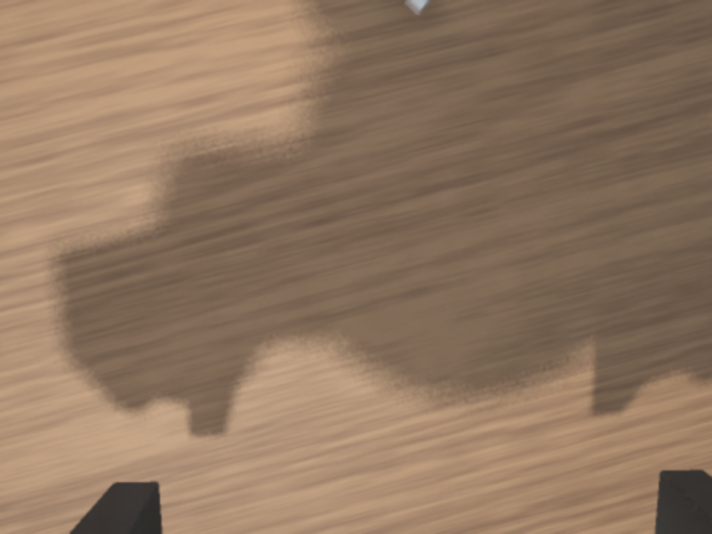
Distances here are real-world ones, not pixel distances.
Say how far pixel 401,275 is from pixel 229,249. 35 mm
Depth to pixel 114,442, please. 125 mm
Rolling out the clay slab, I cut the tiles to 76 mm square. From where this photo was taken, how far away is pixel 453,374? 127 mm
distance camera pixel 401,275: 122 mm
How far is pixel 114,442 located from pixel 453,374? 72 mm
